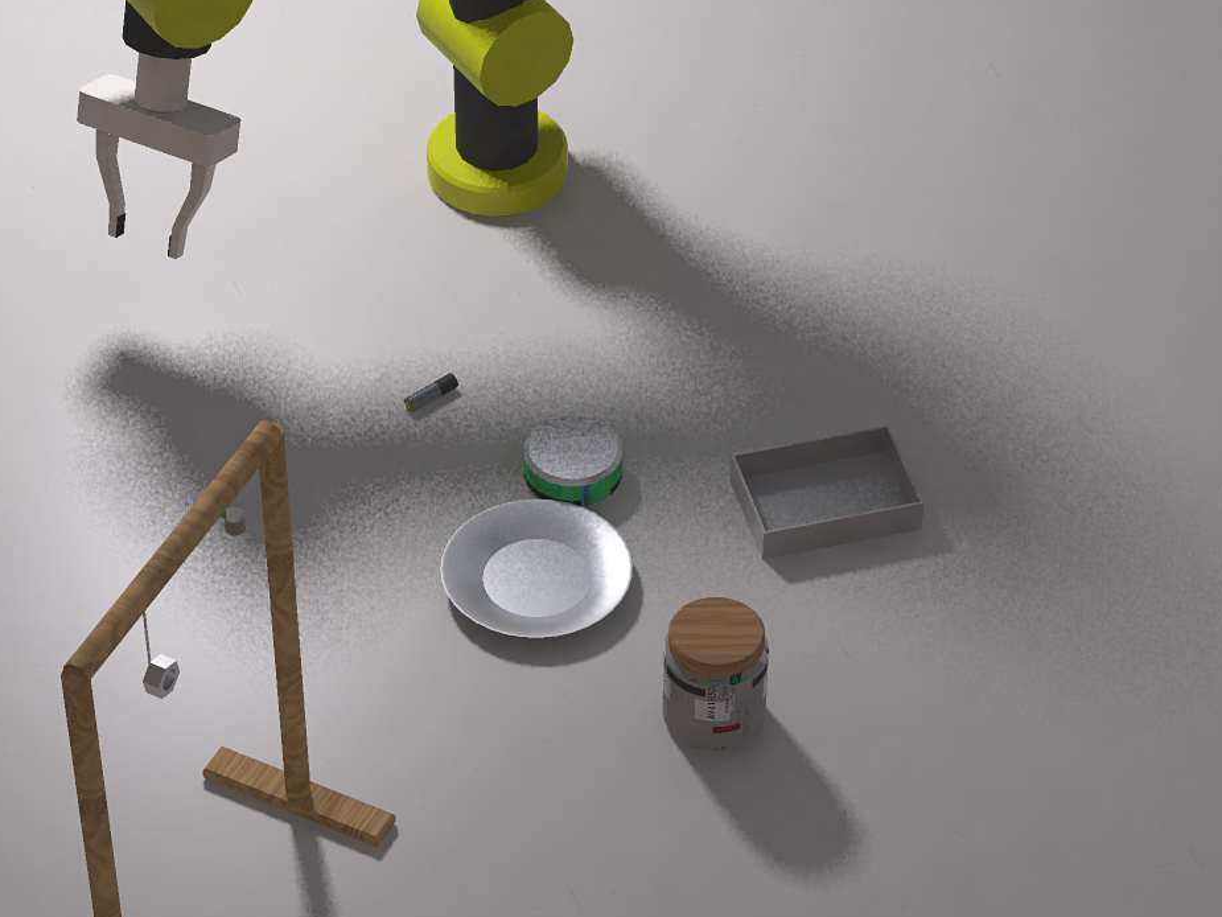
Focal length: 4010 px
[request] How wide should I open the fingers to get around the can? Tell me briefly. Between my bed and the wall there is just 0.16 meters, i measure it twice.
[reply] 0.08 meters, roughly.
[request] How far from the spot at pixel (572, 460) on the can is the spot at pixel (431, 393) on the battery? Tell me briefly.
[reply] Close to 0.17 meters.
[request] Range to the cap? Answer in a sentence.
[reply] The camera is 2.88 meters from the cap.
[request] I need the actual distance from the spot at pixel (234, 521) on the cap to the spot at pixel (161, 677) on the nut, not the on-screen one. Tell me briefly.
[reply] Estimated: 0.13 meters.
